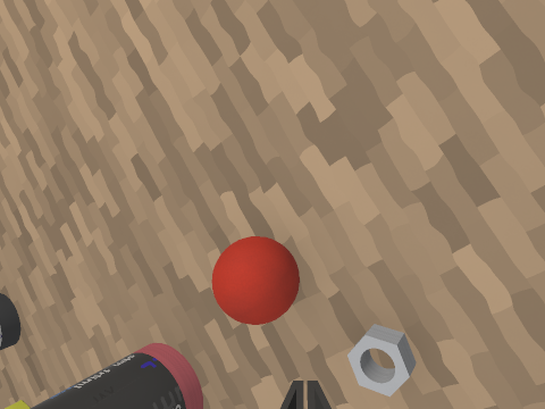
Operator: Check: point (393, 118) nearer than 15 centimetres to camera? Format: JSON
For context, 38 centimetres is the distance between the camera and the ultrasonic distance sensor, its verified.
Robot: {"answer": false}
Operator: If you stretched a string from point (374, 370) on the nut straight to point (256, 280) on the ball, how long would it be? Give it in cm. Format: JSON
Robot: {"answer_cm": 7}
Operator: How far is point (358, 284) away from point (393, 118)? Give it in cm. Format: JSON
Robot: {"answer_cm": 8}
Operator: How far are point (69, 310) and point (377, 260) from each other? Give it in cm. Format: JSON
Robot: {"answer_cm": 25}
